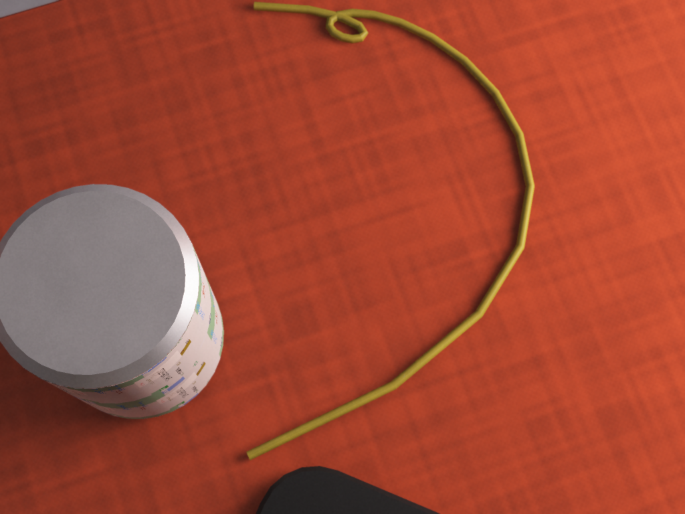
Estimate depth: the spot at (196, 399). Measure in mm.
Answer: 440 millimetres
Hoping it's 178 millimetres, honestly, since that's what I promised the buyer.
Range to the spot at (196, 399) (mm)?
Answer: 440 millimetres
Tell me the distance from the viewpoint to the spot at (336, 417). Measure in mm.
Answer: 437 millimetres
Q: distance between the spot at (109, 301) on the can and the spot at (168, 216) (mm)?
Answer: 37 millimetres
